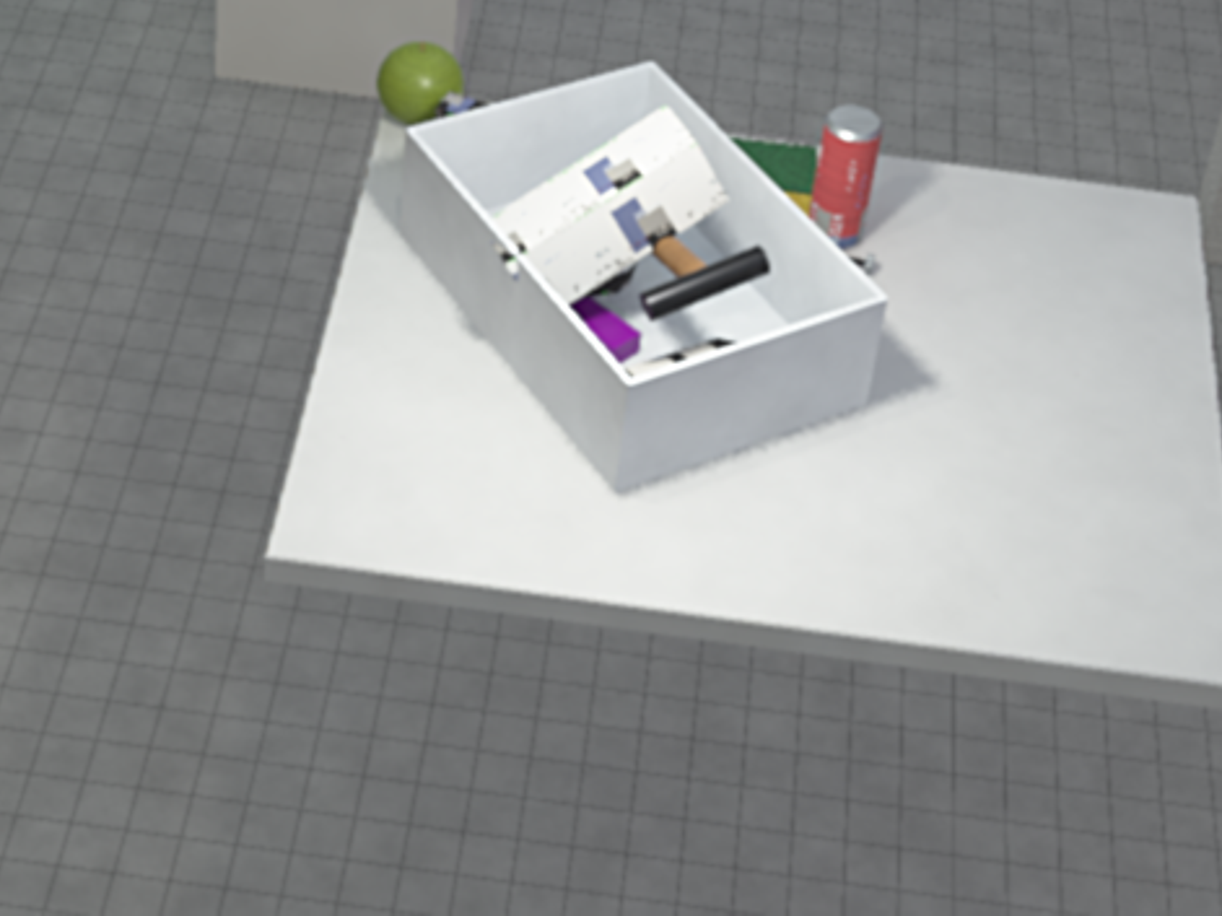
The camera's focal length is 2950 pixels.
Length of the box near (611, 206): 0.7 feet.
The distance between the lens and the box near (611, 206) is 10.2 feet.
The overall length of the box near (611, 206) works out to 0.7 feet.
